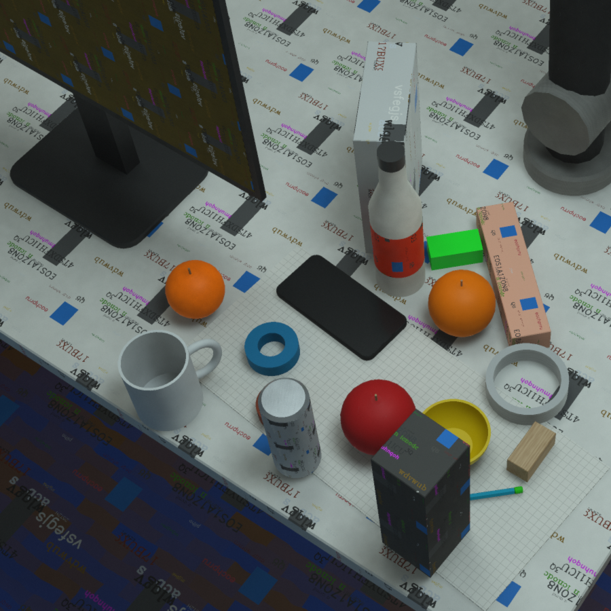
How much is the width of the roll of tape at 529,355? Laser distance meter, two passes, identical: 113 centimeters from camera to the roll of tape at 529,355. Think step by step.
Depth ~ 113.0 cm (your figure)
Endpoints: (485, 384), (568, 384)
Span in the image = 568 - 485 = 83 px
Focal length ~ 1300 px
Physical span = depth * span in the image / focal length = 113.0 * 83 / 1300 = 7.2 cm
